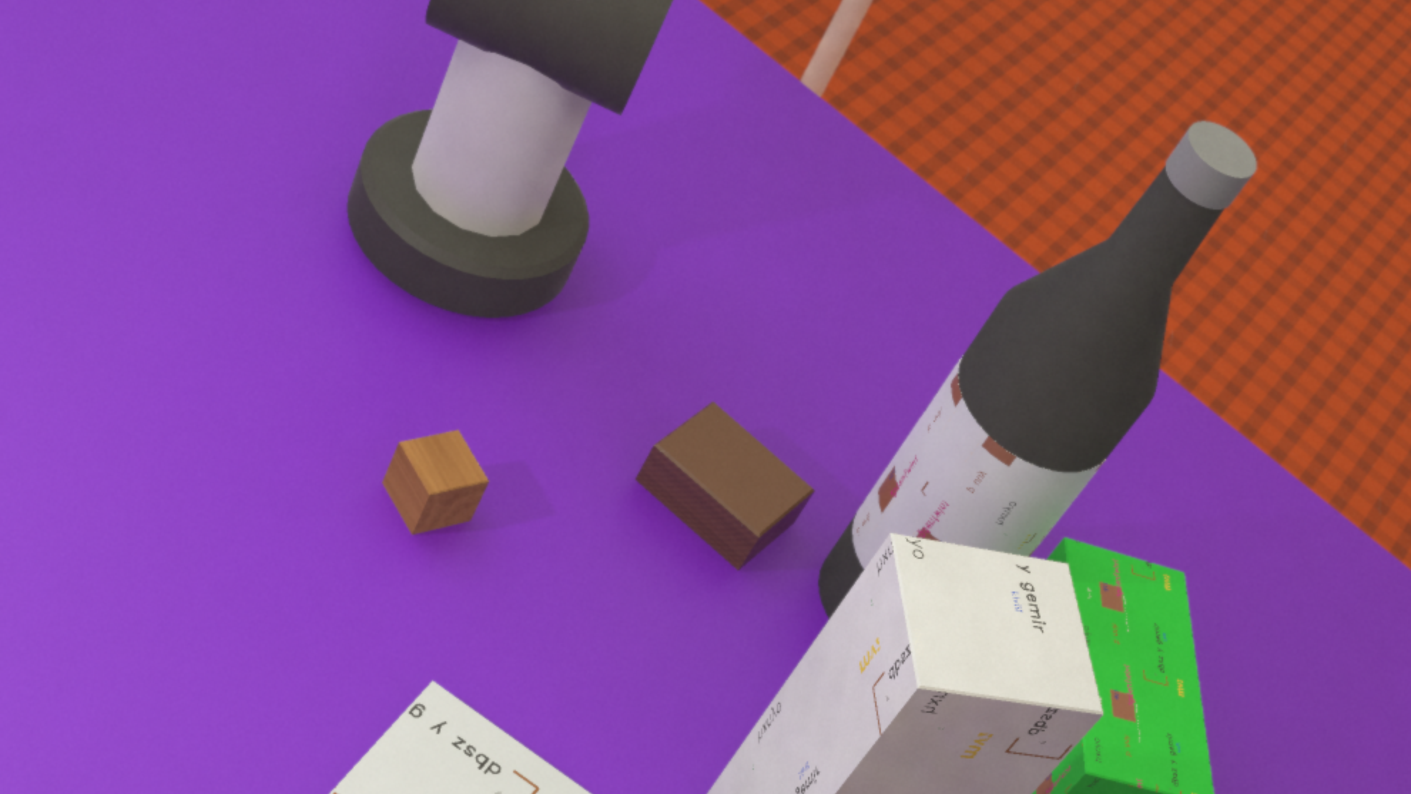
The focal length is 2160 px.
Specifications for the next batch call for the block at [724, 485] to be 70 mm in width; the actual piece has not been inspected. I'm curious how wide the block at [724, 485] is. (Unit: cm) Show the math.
Depth ~ 99.3 cm
Opposite edges: (668, 435), (780, 534)
Apparent size = sqrt((780 - 668)**2 + (534 - 435)**2) = 149 px
Real size = depth * apparent size / focal length = 99.3 * 149 / 2160 = 6.8 cm
